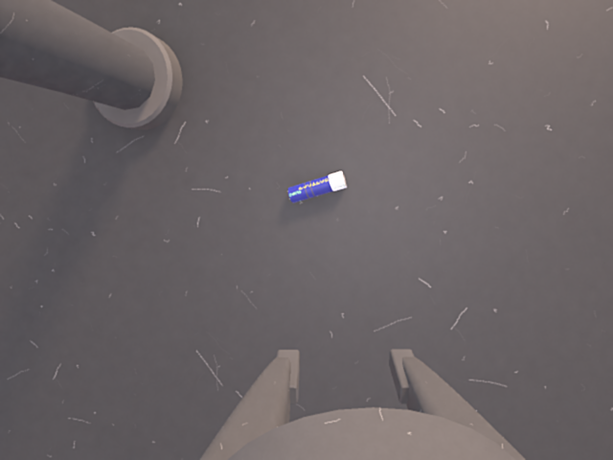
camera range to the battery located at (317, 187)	332mm
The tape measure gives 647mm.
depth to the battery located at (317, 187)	647mm
